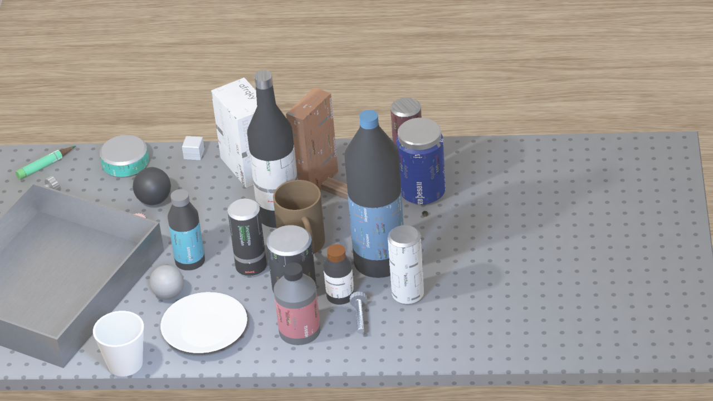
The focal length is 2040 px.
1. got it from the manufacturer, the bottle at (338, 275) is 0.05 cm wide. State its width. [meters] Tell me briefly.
About 0.05 meters, going by the photo. Is 0.05 cm a typo?
